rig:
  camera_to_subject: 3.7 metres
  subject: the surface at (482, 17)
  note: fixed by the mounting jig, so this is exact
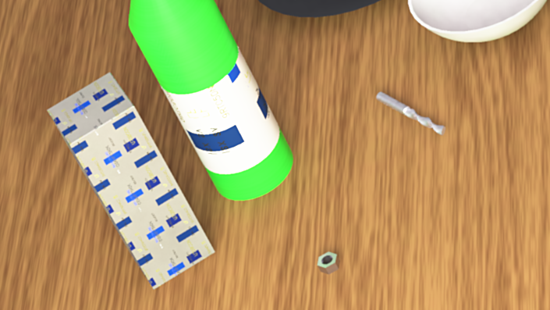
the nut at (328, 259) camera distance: 3.5 metres
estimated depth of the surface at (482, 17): 3.7 metres
